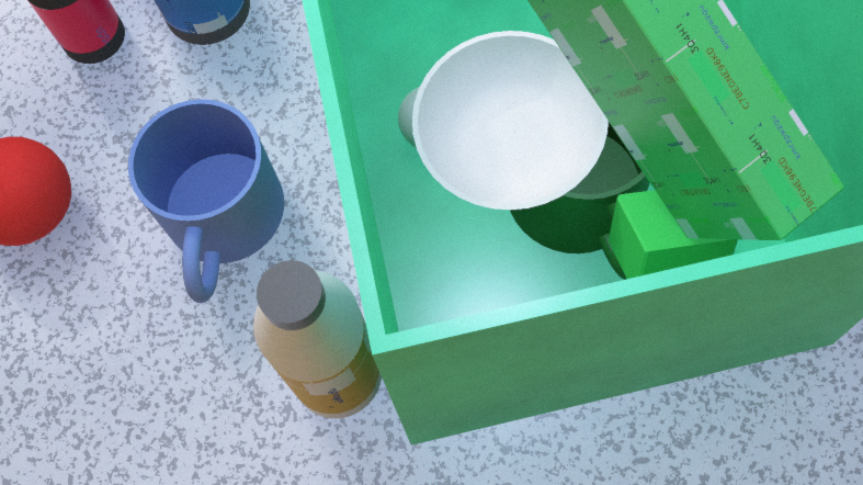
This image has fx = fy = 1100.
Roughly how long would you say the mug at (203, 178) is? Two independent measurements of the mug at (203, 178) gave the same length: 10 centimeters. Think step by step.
Actual size ≈ 10.0 cm, as given
So the length is 10.0 cm.
